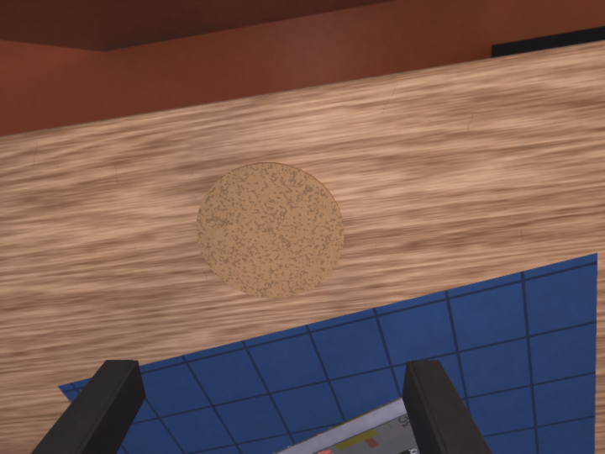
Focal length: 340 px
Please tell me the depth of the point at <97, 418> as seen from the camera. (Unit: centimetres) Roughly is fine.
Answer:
Around 9 cm.
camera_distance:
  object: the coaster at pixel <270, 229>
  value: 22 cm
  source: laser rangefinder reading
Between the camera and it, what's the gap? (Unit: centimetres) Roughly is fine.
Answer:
It's 22 cm.
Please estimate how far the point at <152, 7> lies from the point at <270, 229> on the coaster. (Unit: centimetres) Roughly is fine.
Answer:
I get 58 cm.
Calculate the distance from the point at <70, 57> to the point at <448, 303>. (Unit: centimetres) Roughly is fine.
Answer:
118 cm
